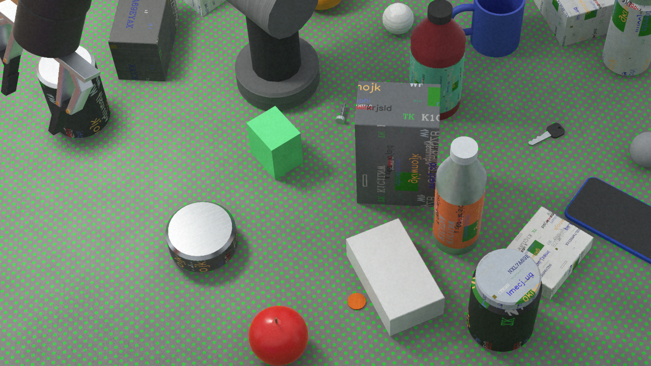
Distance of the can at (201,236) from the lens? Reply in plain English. Roughly 1.408m from the viewpoint.
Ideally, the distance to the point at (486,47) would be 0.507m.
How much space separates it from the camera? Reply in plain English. Approximately 1.585m.
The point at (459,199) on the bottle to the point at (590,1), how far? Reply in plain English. 0.413m
